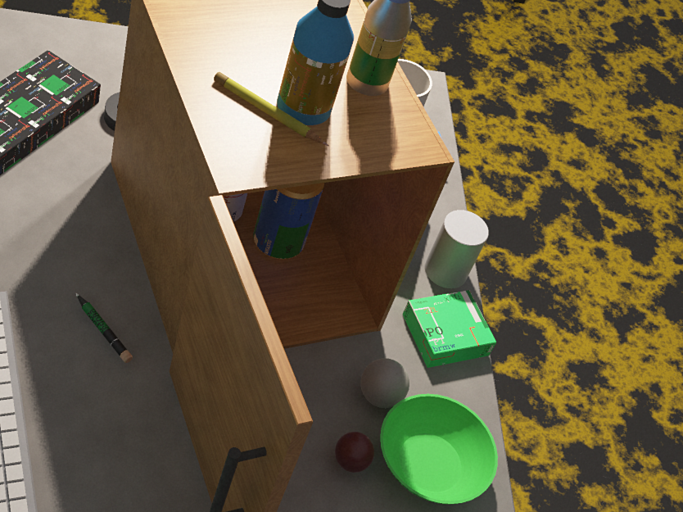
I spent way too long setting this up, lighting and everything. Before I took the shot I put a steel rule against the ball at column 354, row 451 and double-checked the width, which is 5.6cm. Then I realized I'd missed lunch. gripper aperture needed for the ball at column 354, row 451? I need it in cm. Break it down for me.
Real span = 5.6 cm (your figure)
So the width is 5.6 cm.
